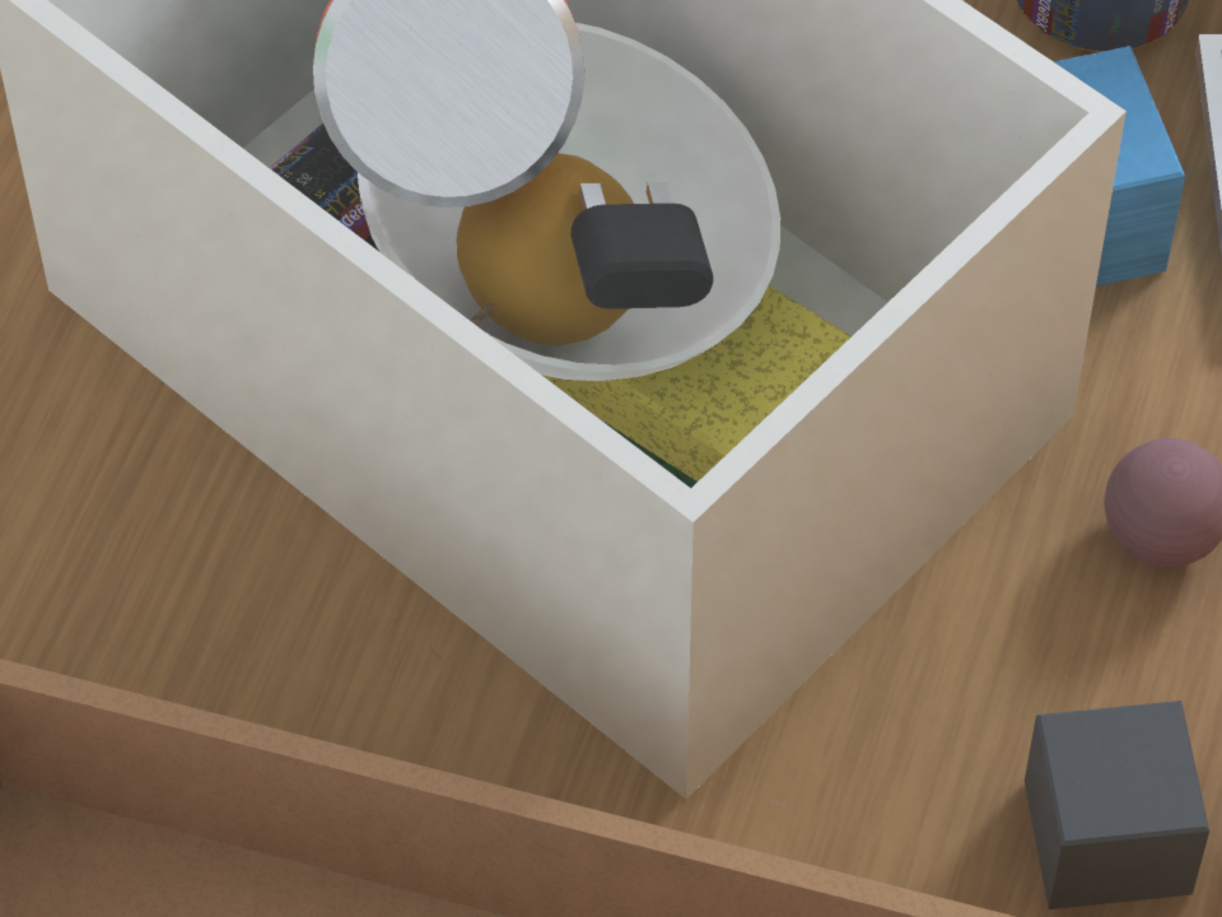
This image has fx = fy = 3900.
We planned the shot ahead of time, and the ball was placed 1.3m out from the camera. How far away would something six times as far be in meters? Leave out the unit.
7.8

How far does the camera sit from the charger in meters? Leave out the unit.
1.2

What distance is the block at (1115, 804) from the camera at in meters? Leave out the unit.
1.2

